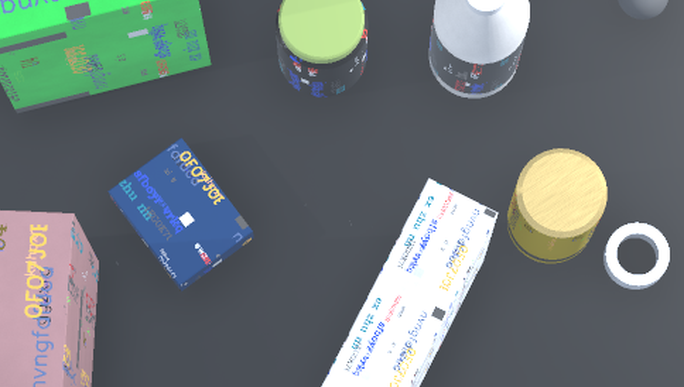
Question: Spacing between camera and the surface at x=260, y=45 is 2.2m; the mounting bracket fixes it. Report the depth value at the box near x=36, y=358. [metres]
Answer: about 1.94m

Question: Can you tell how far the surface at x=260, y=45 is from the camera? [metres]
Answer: 2.2m

